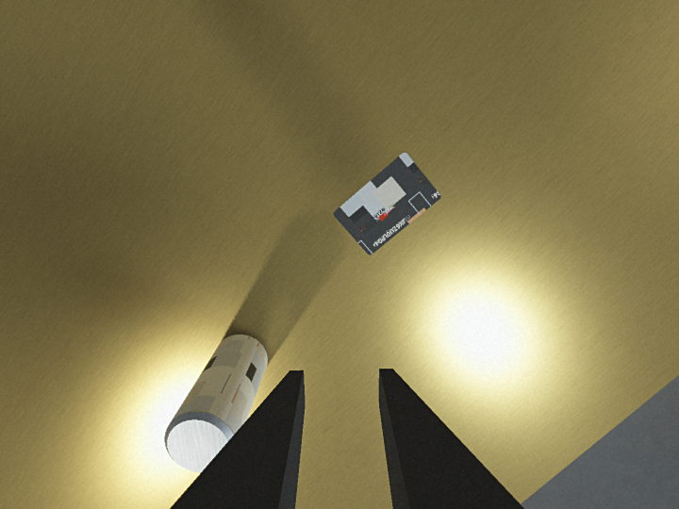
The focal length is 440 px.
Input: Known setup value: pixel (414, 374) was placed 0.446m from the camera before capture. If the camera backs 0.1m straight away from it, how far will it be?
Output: 0.546m
